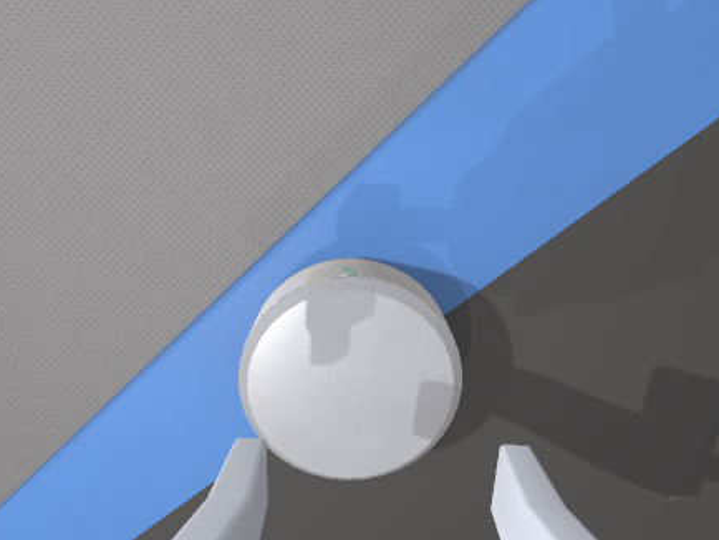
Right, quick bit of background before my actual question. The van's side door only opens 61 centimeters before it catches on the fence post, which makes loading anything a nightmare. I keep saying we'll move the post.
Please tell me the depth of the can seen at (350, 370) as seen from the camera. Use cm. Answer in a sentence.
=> The can seen at (350, 370) is at a depth of 20.3cm.
